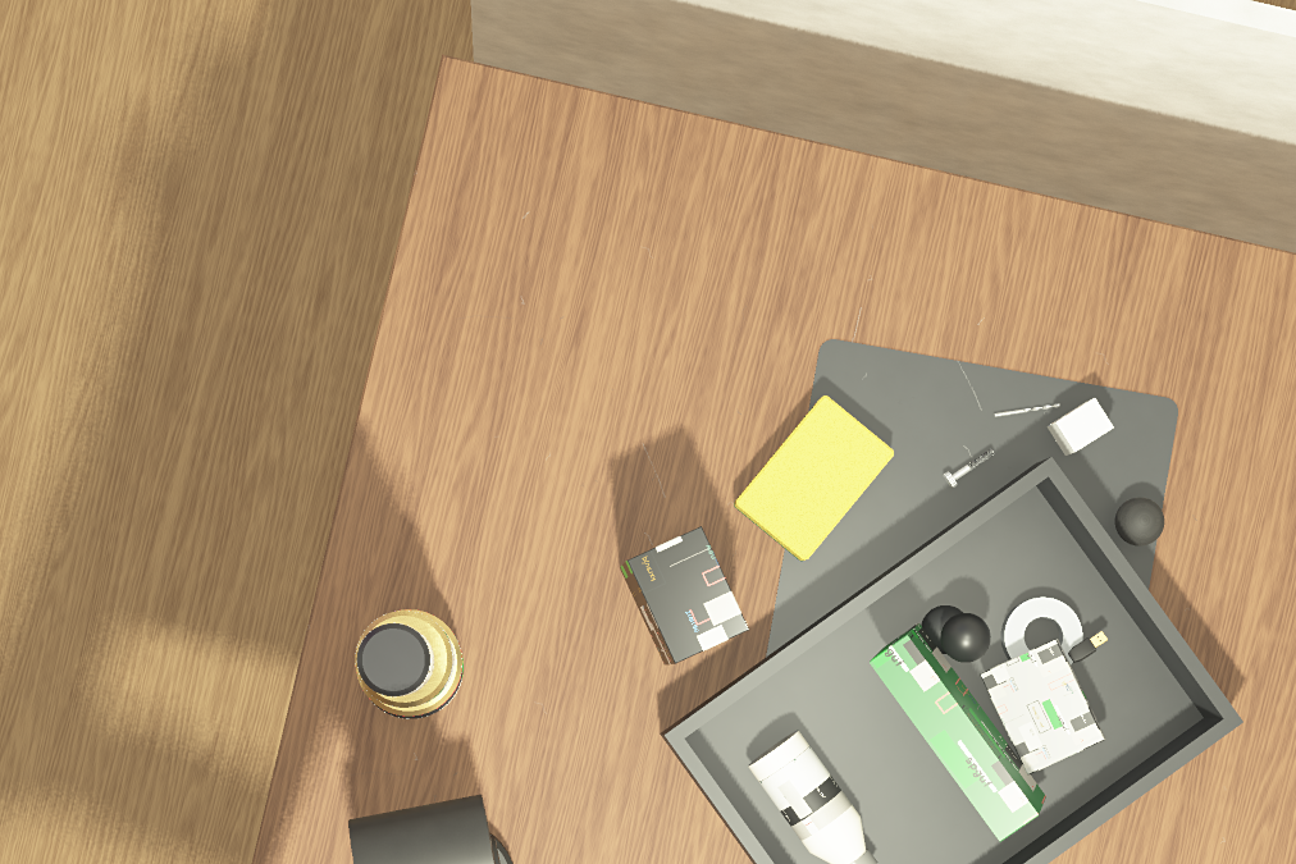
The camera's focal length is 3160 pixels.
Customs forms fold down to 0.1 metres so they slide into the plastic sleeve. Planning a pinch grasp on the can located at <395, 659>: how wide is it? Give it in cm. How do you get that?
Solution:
Distance from the camera ~ 226.4 cm
Edge pixels: (357, 659), (433, 659)
Size in pixels = 433 - 357 = 76 px
Real size = distance from the camera * size in pixels / focal length = 226.4 * 76 / 3160 = 5.4 cm
